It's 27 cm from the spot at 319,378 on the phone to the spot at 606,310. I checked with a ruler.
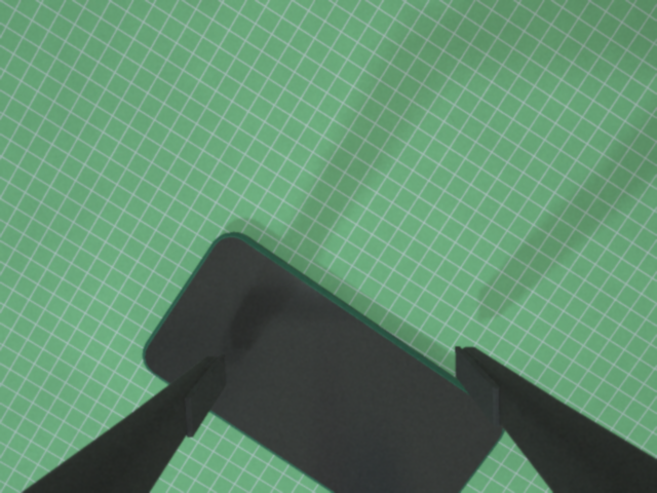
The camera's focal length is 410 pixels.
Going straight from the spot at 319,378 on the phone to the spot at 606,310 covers 27 cm.
